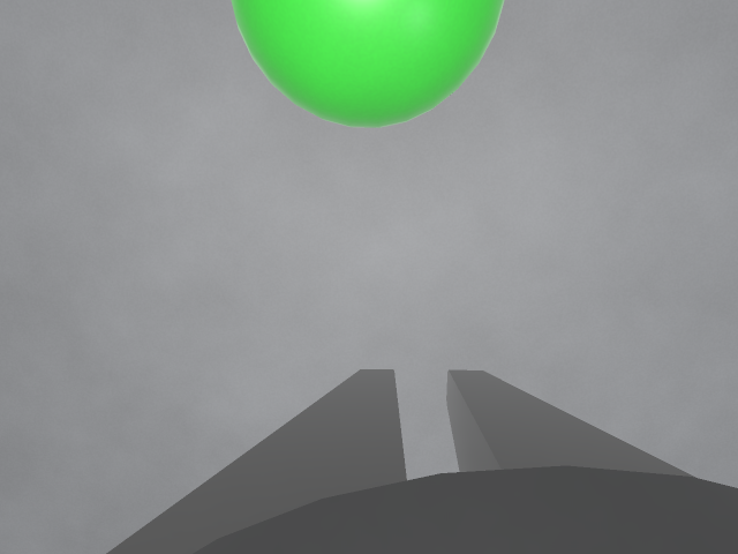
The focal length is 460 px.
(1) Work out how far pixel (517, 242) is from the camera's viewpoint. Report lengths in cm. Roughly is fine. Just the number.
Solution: 16
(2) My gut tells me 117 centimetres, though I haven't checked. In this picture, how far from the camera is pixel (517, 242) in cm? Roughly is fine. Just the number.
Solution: 16
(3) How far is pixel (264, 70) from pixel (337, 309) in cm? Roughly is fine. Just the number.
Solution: 9
